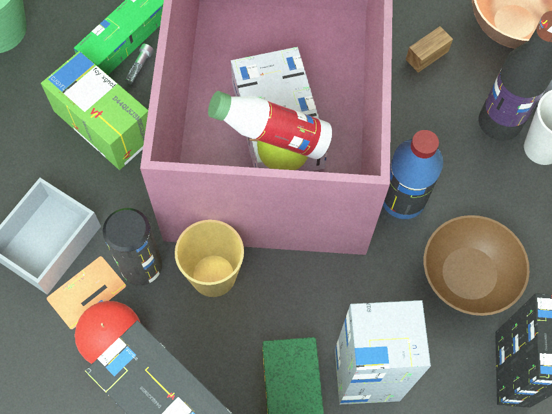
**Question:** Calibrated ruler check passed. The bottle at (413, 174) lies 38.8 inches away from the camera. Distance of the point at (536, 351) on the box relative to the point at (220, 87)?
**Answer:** I get 21.8 inches.

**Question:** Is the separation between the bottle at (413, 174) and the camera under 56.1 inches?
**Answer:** yes

